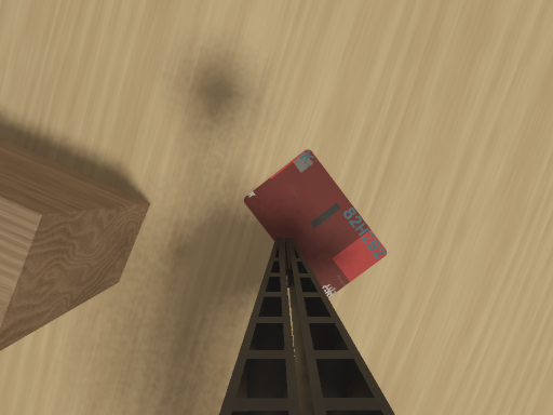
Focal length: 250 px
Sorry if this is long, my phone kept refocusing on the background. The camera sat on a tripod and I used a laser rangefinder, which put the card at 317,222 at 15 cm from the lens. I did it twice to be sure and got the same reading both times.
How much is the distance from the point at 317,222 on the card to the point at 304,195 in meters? 0.018 m
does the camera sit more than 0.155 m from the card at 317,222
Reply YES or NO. NO
